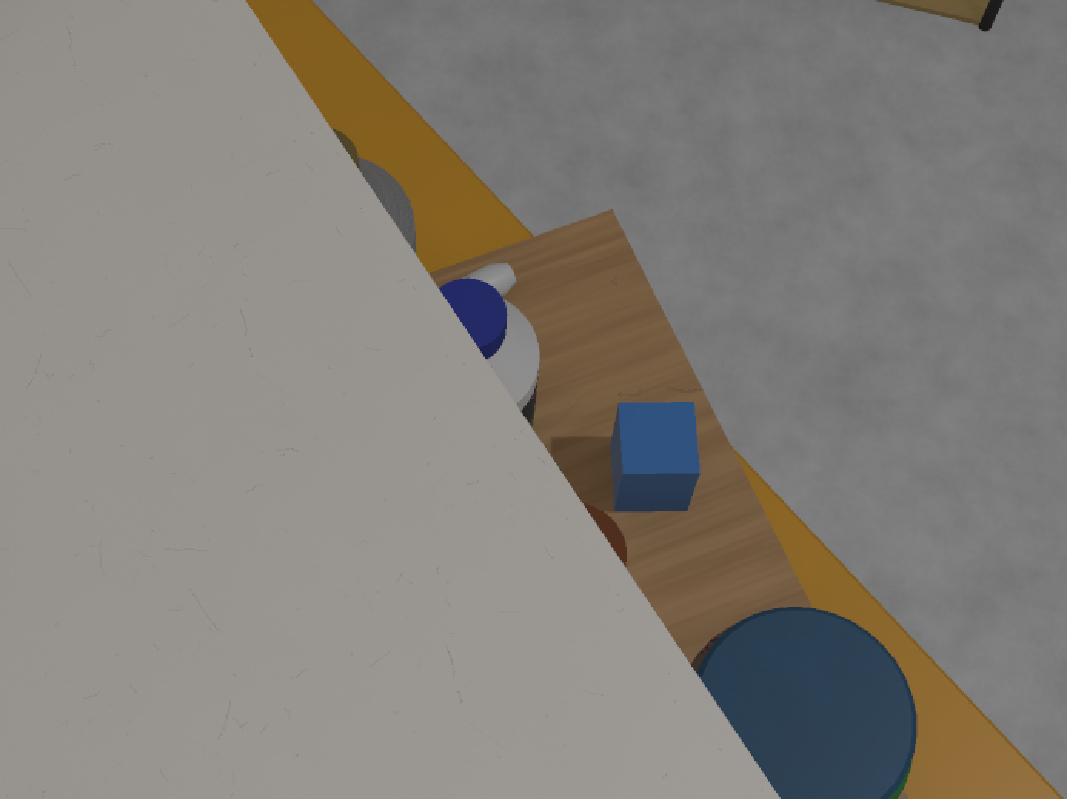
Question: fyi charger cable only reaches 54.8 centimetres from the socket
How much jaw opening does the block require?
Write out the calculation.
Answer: Distance ≈ 70.4 cm
Edge pixels: (612, 457), (698, 455)
Apparent size = √((698 − 612)² + (457 − 455)²) = 86 px
Focal length ≈ 1730 px
Real size = distance × apparent size ÷ focal length = 70.4 × 86 ÷ 1730 = 3.5 cm
